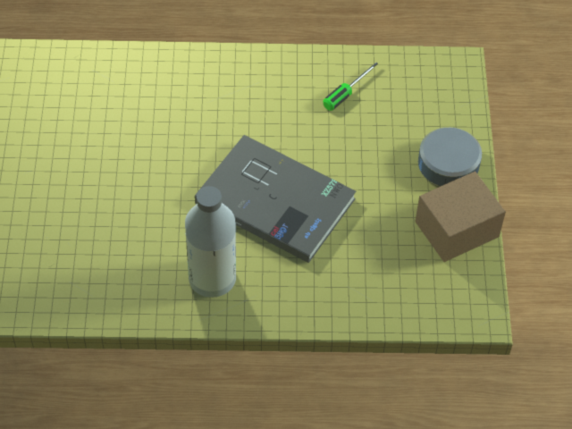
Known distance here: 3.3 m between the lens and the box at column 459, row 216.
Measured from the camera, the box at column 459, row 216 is 3.3 m away.
